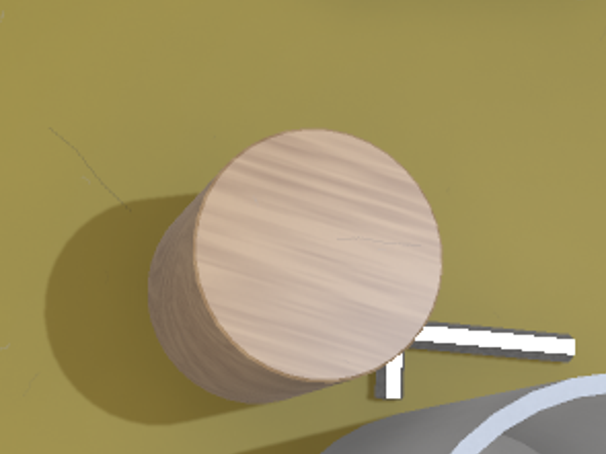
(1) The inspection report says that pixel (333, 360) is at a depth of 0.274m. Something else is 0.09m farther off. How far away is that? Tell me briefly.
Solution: That comes to 0.364m.
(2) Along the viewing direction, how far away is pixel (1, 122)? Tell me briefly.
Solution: Pixel (1, 122) is at a depth of 0.322m.
